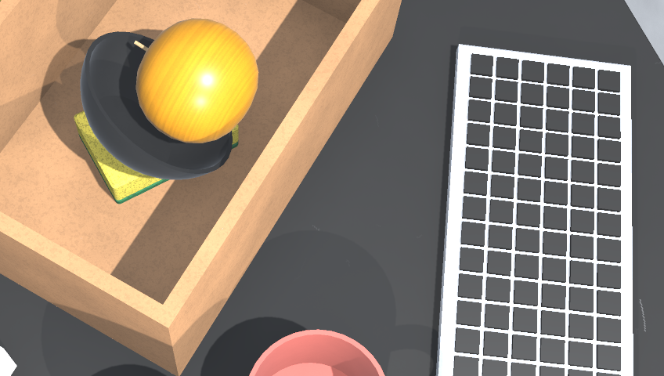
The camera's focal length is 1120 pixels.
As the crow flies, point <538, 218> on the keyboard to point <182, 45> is 274 millimetres.
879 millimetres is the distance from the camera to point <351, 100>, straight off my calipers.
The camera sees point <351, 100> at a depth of 879 millimetres.
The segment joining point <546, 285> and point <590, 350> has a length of 56 millimetres.
